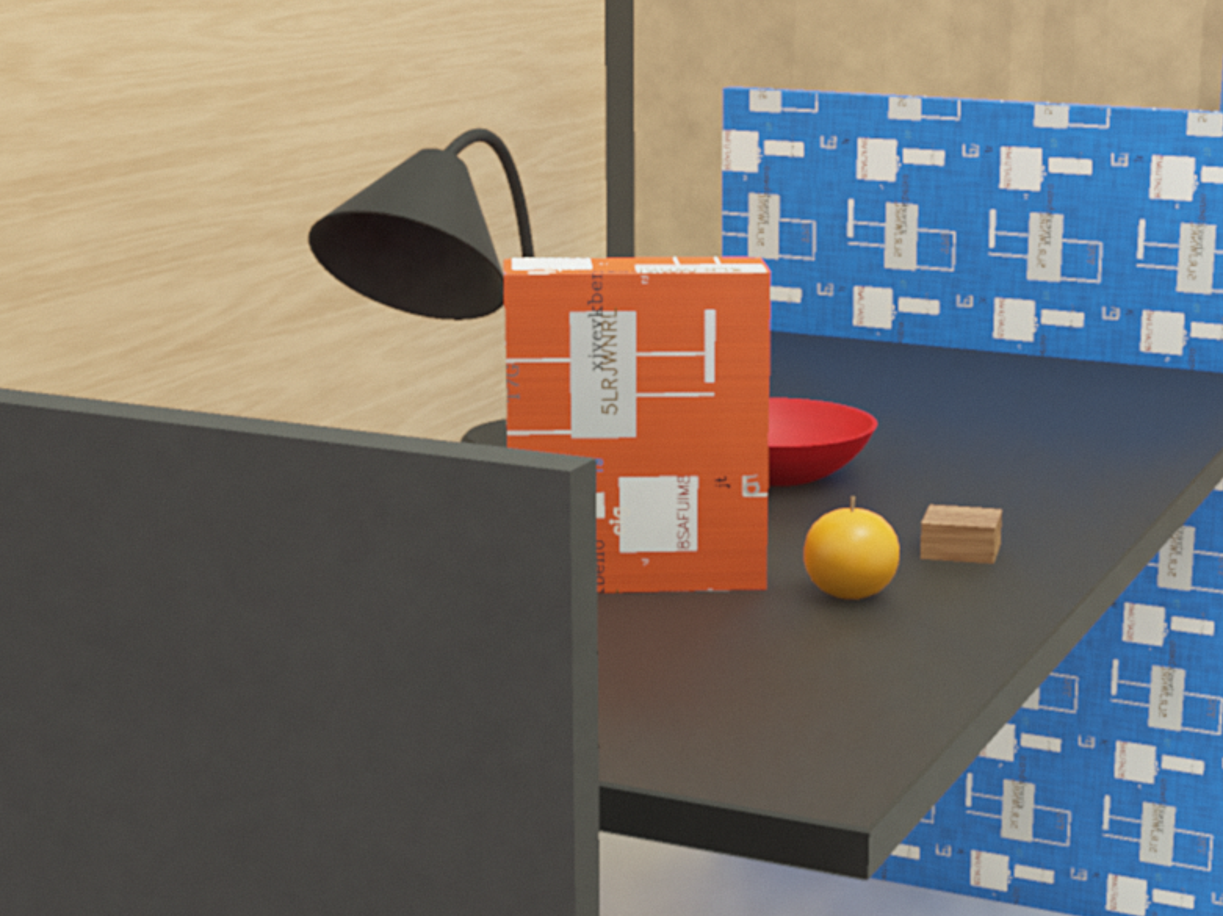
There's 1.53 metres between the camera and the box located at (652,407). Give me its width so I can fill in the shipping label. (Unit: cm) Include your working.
Depth: about 153.0 cm (from the question)
Endpoints: (508, 425), (768, 425)
Span in pixels = 768 - 508 = 260 px
Focal length: about 2300 px
Physical span = depth * span in pixels / focal length = 153.0 * 260 / 2300 = 17.3 cm
